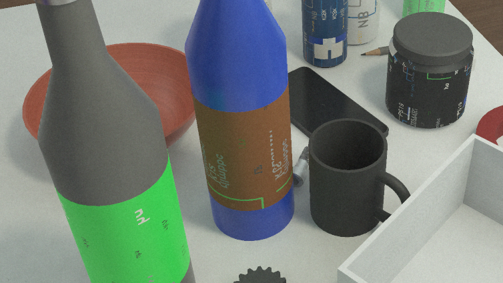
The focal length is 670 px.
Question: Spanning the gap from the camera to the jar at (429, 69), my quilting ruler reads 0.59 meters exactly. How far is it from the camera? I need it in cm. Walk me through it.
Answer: Depth = 59.0 cm, as given
So the depth is 59.0 cm.
